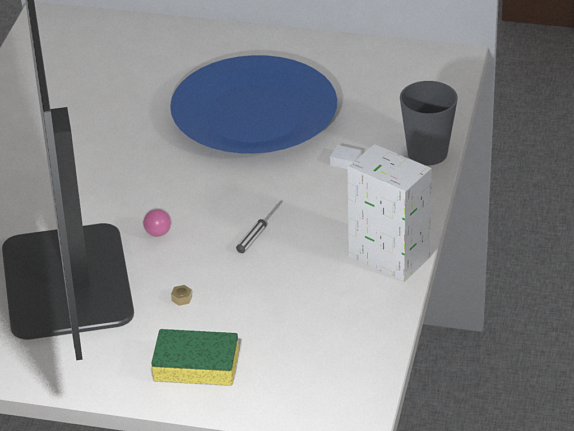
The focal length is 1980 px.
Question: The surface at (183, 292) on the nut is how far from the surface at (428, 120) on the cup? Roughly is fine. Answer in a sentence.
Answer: The vector from the surface at (428, 120) on the cup to the surface at (183, 292) on the nut has a length of 0.5 m.

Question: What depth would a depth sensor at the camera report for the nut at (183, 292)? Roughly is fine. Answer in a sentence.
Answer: The camera is separated from the nut at (183, 292) by 2.8 m.

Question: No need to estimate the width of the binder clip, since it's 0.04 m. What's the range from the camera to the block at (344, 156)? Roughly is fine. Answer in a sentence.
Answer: Along the camera's viewing axis, the block at (344, 156) is 3 m out.

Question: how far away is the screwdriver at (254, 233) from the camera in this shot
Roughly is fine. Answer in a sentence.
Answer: The distance between the lens and the screwdriver at (254, 233) is 2.8 m.

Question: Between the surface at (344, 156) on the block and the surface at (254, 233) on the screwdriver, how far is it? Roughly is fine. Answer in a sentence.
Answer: Measured point to point, the surface at (254, 233) on the screwdriver and the surface at (344, 156) on the block are 0.2 m apart.

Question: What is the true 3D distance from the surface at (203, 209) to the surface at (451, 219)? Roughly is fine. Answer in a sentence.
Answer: The vector from the surface at (203, 209) to the surface at (451, 219) has a length of 0.7 m.

